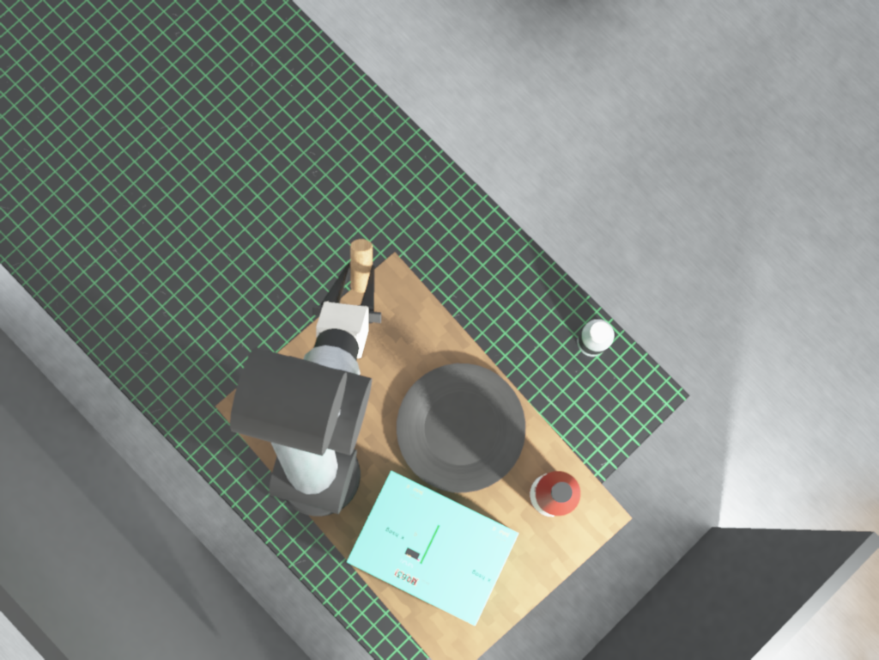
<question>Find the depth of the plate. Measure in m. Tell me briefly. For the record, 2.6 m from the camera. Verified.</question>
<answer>2.6 m.</answer>
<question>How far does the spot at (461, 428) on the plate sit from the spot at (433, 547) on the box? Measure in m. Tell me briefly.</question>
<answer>I get 0.26 m.</answer>
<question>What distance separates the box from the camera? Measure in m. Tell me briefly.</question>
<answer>2.49 m.</answer>
